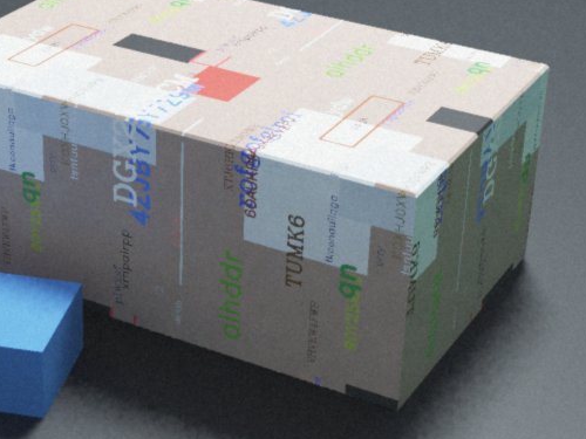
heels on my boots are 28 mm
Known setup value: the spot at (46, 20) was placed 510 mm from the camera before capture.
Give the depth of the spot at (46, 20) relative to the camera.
The camera is 510 mm from the spot at (46, 20).
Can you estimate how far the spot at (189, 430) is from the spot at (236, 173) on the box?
71 mm
